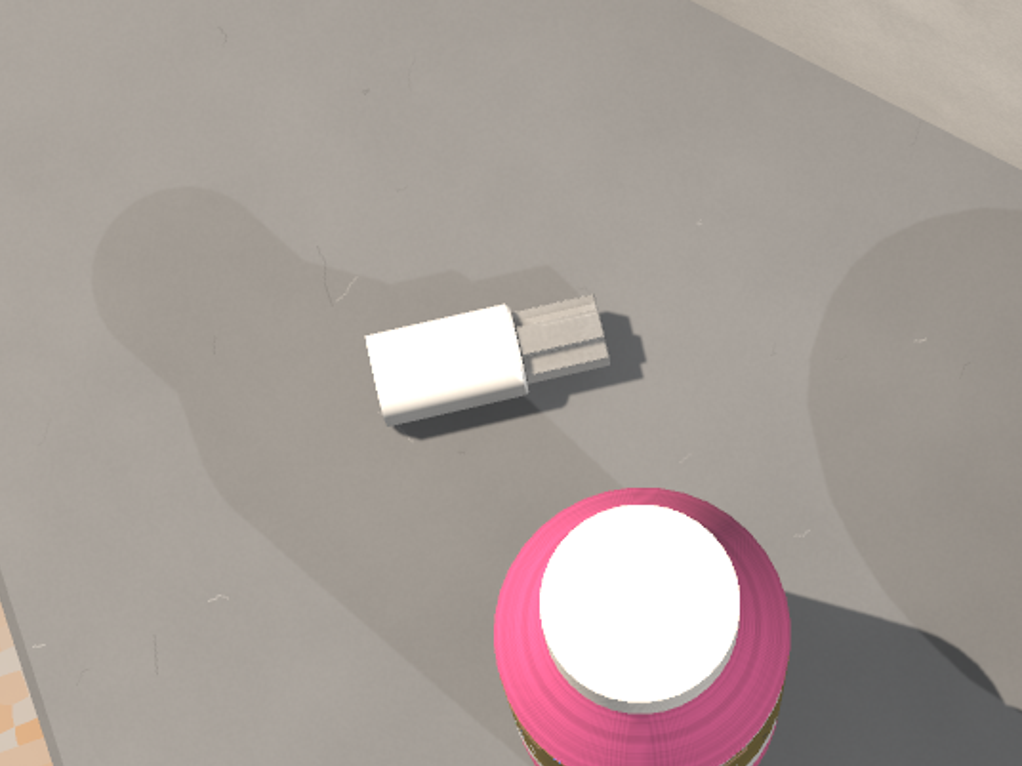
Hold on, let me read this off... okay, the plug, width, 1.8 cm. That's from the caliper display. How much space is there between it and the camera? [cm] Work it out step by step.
True size ≈ 1.8 cm (as stated)
Opposite edges: (478, 311), (499, 398)
Size in the image = sqrt((499 - 478)^2 + (398 - 311)^2) = 89 px
Focal length ≈ 3700 px
Distance from the camera = focal length * true size / size in the image = 3700 * 1.8 / 89 = 74.8 cm
